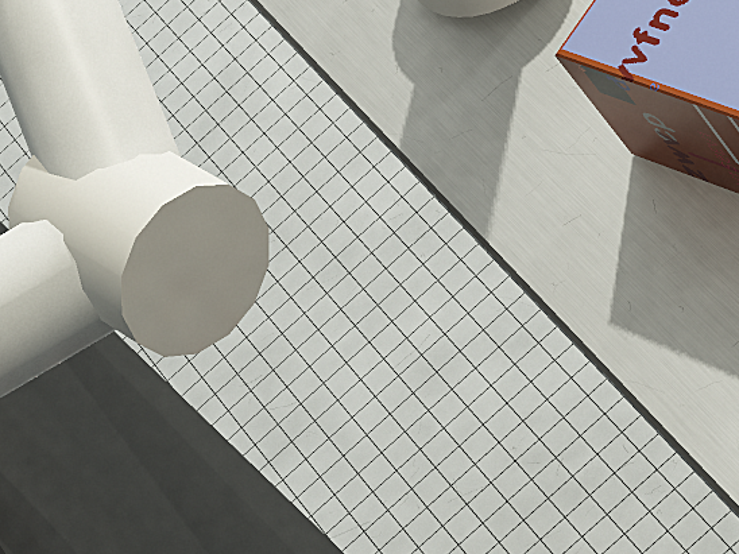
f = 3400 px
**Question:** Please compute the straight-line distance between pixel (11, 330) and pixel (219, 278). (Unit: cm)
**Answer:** Roughly 6.7 cm

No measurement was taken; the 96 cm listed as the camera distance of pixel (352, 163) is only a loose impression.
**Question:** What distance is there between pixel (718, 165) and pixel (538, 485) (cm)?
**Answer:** Roughly 110.2 cm

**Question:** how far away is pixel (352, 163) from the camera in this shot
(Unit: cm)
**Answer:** Roughly 249.9 cm

